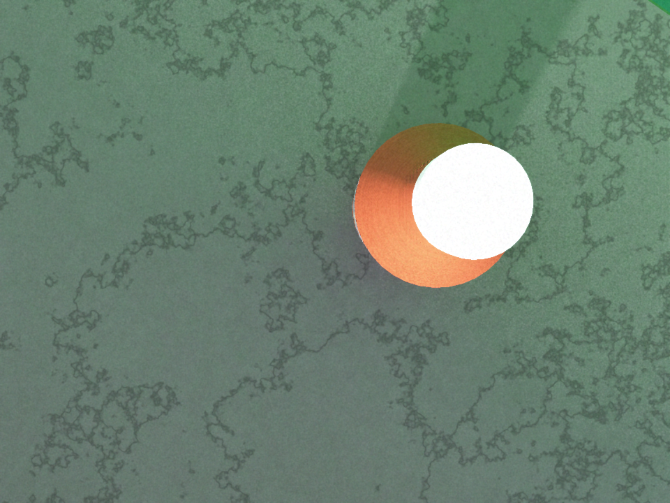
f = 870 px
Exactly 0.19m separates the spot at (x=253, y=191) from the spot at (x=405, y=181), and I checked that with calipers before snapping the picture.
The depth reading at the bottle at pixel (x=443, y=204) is 0.22m.
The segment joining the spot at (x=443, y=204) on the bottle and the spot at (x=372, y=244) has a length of 0.09m.
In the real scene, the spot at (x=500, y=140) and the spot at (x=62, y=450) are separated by 0.28m, point to point.
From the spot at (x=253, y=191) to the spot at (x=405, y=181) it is 0.19m.
